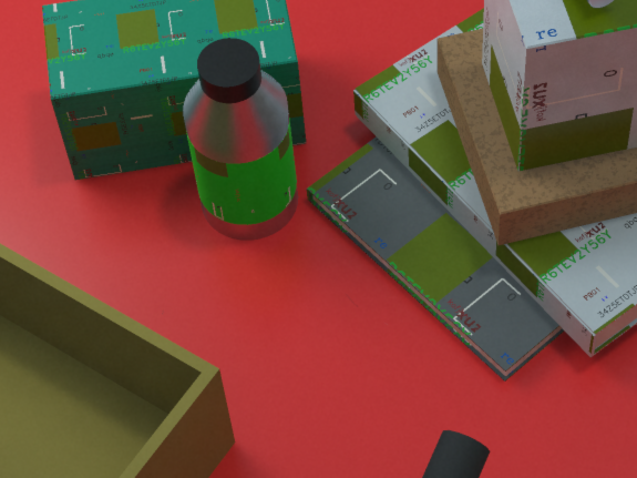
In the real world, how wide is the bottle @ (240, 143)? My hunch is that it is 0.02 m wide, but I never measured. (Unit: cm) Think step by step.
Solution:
Depth: about 86.9 cm
Endpoints: (190, 147), (290, 130)
Size in the image = sqrt((290 - 190)^2 + (147 - 130)^2) = 101 px
Focal length: about 1740 px
Actual size = depth * size in the image / focal length = 86.9 * 101 / 1740 = 5.0 cm
